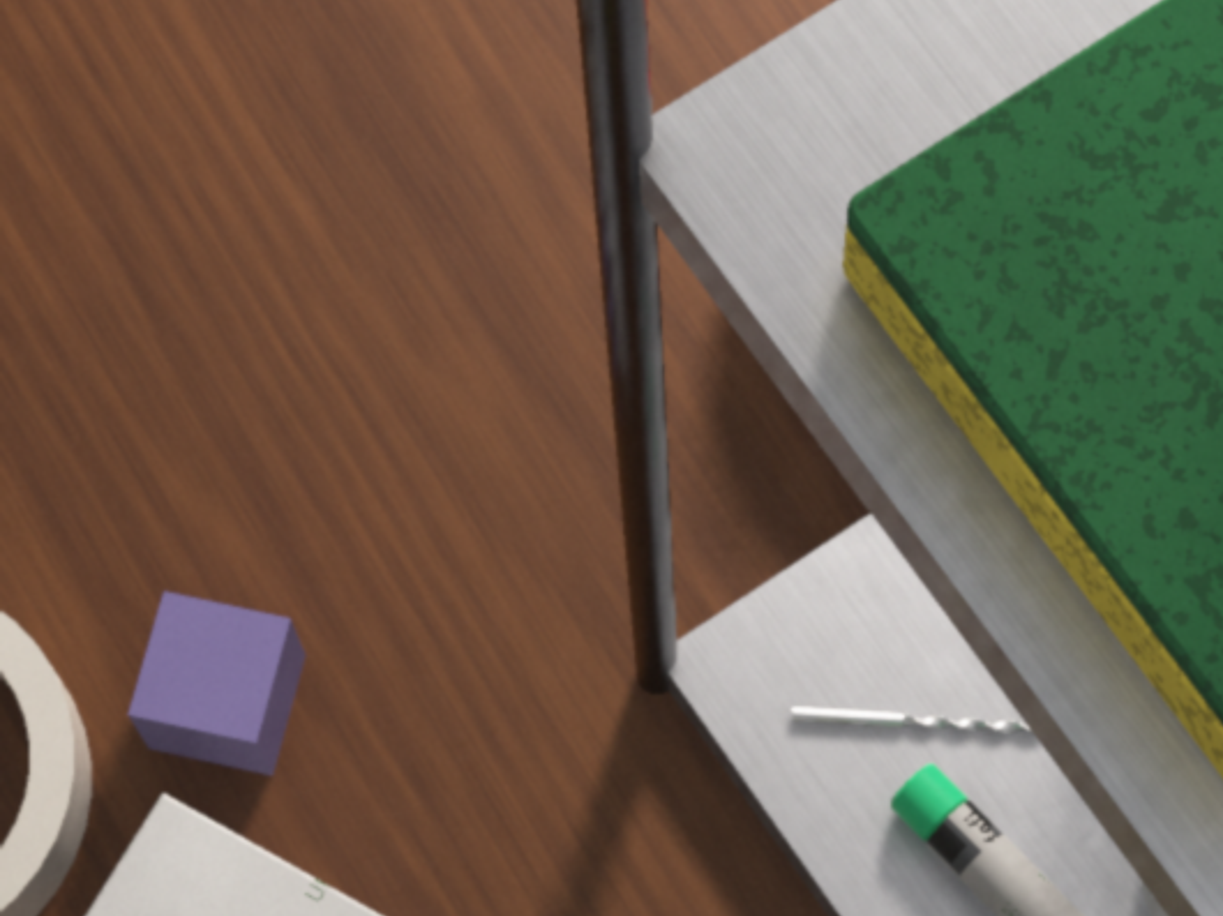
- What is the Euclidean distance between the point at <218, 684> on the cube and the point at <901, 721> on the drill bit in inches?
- roughly 6.5 in
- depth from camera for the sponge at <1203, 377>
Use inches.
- Looks like 20.6 in.
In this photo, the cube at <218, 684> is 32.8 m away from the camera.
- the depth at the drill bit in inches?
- 33.1 in from the camera.
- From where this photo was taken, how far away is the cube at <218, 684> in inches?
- 32.8 m can't be right. It looks like about 32.8 in.
